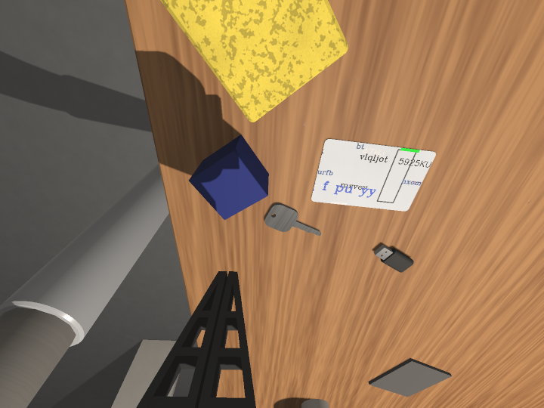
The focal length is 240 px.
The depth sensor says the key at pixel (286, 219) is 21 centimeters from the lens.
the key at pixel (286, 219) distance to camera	21 centimeters.
